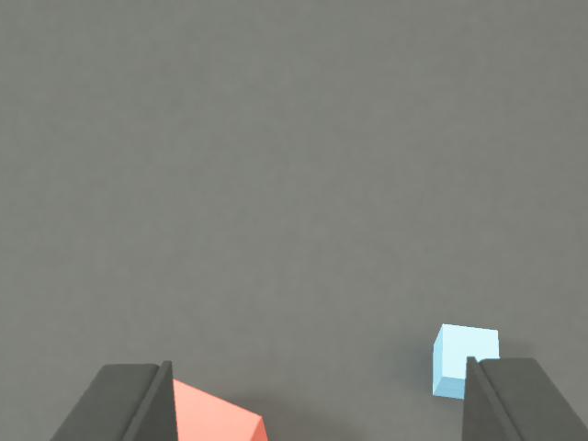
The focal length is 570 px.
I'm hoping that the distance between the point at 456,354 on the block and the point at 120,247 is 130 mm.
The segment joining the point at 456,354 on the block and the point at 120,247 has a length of 171 mm.
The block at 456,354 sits 232 mm from the camera.
